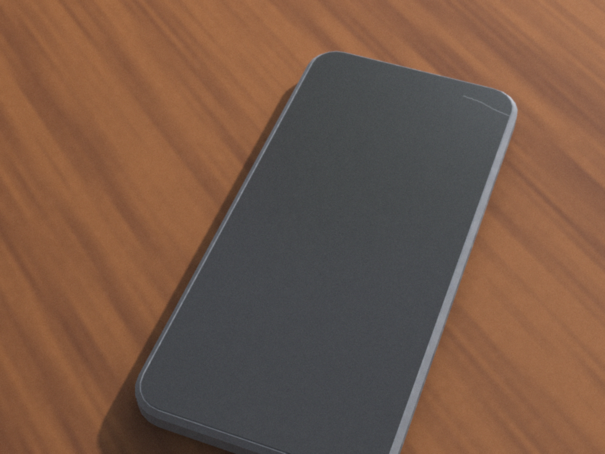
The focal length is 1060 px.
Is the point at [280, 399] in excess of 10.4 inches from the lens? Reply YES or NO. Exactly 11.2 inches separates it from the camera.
YES.
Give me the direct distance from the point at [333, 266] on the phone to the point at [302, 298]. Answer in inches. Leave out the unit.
0.6
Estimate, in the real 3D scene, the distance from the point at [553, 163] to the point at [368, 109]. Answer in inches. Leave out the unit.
2.5
